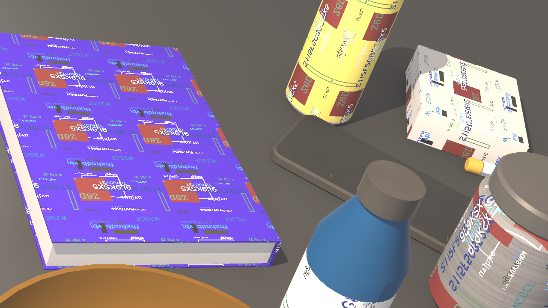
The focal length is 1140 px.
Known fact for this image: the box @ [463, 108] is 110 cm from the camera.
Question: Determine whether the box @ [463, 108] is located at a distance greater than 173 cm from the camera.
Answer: Nope.

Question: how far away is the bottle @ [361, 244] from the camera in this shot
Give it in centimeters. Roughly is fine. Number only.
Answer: 68

